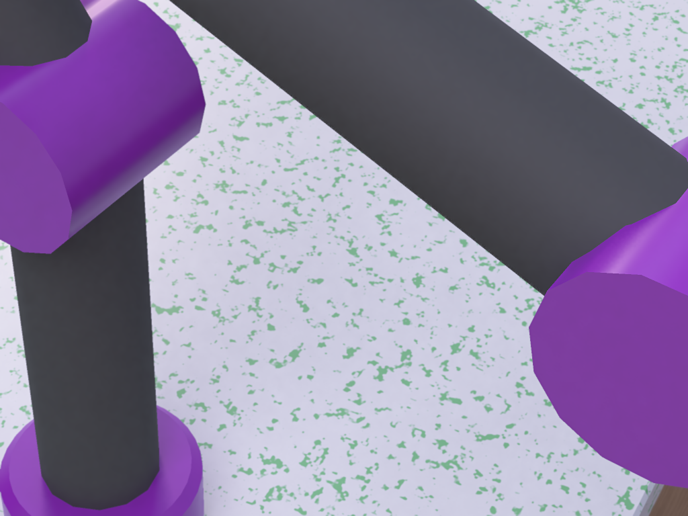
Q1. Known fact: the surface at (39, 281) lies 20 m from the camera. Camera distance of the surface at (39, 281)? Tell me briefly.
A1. I think there's been a mix-up: it looks like 20 inches, not 20 m.

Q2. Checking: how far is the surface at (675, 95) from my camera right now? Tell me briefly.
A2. 32.9 inches or so.

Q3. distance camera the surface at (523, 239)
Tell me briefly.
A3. Close to 13.9 inches.

